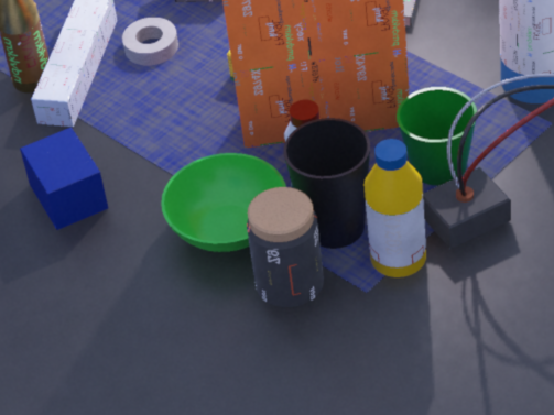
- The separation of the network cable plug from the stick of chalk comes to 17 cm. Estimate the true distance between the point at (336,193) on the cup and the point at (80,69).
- 39 cm
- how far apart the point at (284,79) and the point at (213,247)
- 20 cm
